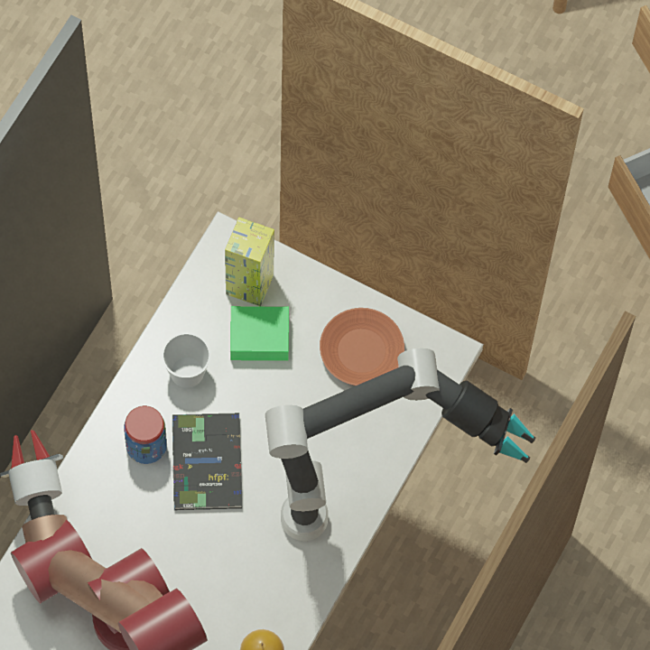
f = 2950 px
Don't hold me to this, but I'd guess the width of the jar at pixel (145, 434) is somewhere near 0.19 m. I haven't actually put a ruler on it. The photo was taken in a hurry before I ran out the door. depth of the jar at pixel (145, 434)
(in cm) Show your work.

Physical size: about 6.9 cm
Opposite edges: (125, 436), (165, 432)
Size in pixels = sqrt((165 - 125)^2 + (436 - 432)^2) = 40 px
Distance from the camera = focal length * physical size / size in pixels = 2950 * 6.9 / 40 = 508.9 cm
